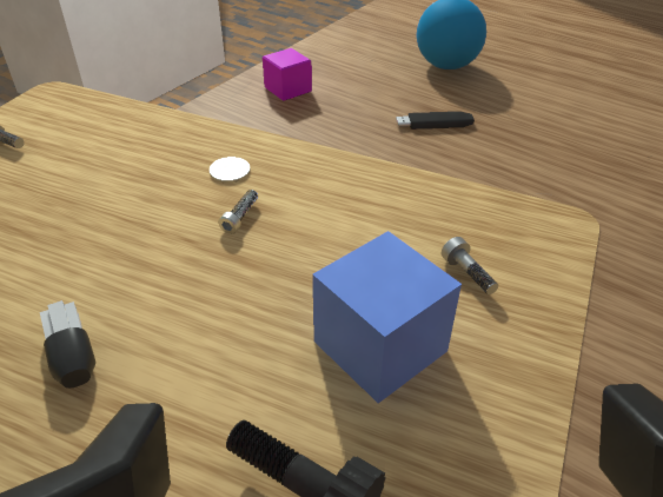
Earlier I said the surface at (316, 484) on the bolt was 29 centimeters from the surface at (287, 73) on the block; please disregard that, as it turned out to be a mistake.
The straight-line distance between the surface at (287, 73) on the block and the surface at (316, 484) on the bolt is 24 centimeters.
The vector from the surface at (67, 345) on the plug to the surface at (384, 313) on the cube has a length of 11 centimeters.
